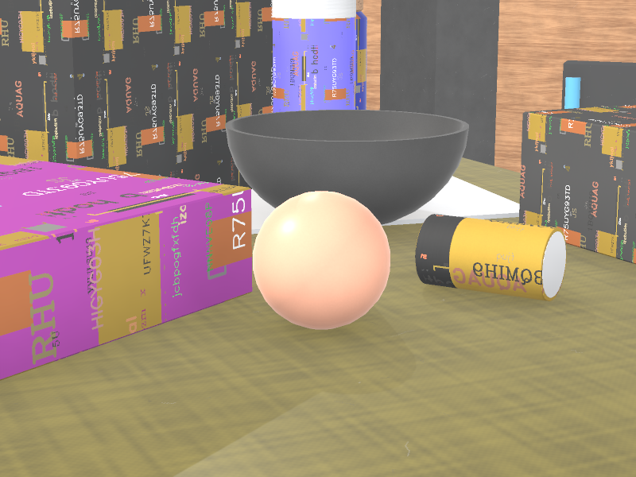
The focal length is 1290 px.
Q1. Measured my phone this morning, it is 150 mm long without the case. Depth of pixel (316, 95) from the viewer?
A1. It's 916 mm away.

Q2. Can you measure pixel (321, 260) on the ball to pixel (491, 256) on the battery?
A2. Looks like 102 mm.

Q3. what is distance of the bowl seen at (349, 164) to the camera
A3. Close to 674 mm.

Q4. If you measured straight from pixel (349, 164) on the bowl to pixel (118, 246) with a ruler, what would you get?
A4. The distance is about 192 mm.

